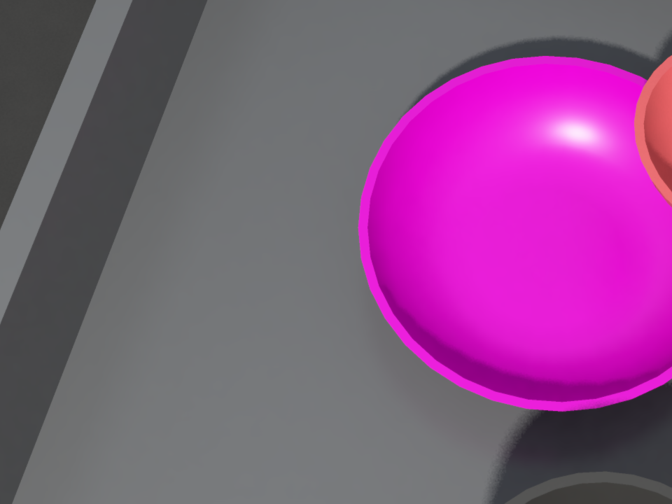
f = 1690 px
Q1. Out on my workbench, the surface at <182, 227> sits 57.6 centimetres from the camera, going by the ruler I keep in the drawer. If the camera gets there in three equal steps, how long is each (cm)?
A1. 19.2 centimetres

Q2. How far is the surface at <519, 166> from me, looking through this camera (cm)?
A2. Around 57.5 centimetres

